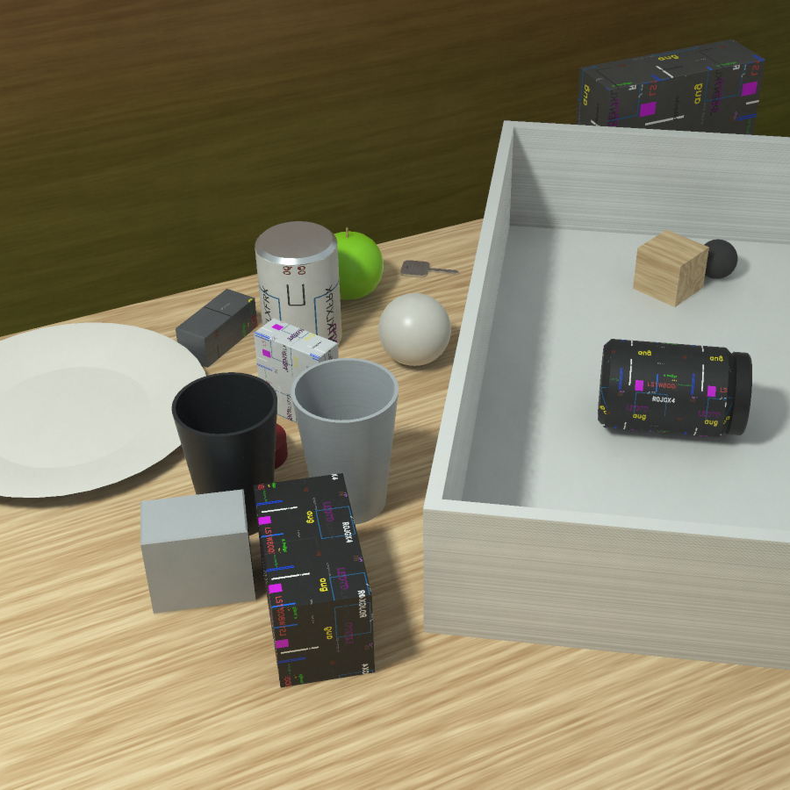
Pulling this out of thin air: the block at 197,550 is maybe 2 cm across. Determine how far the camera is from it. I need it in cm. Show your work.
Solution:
Physical size ≈ 7.5 cm
Edges: (143, 557), (249, 545)
Size in the image = √((249 − 143)² + (557 − 545)²) = 107 px
Focal length ≈ 1280 px
Distance from the camera = focal length × physical size ÷ size in the image = 1280 × 7.5 ÷ 107 = 89.7 cm
